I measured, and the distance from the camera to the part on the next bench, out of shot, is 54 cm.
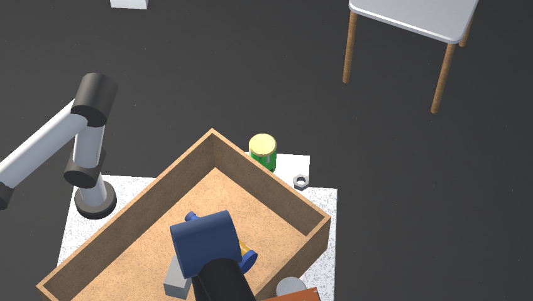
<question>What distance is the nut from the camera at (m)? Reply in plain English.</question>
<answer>Approximately 2.46 metres.</answer>
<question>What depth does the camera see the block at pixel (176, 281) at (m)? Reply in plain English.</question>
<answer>It's roughly 2.25 metres from the lens.</answer>
